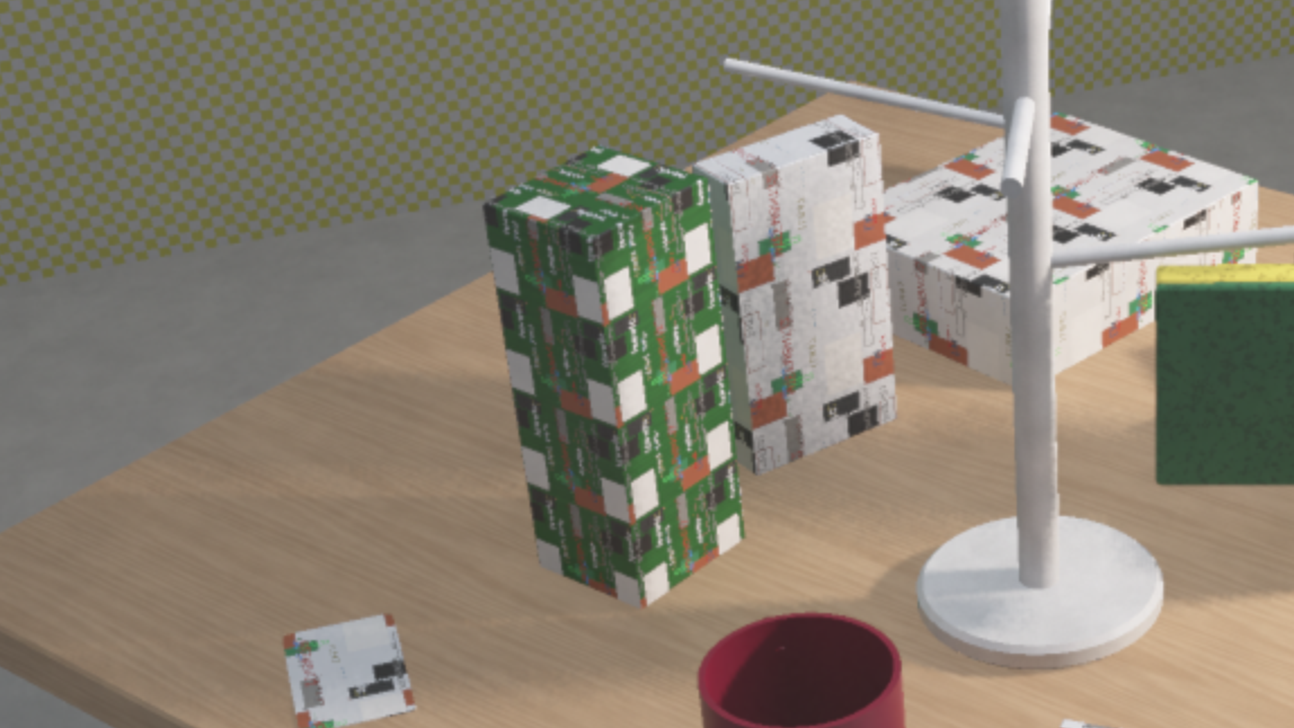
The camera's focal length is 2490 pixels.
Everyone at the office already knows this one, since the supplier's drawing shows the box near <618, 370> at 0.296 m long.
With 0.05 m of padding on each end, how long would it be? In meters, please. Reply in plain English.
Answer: That comes to 0.396 m.
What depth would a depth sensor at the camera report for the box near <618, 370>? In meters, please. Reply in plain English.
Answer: Depth: 1.568 m.
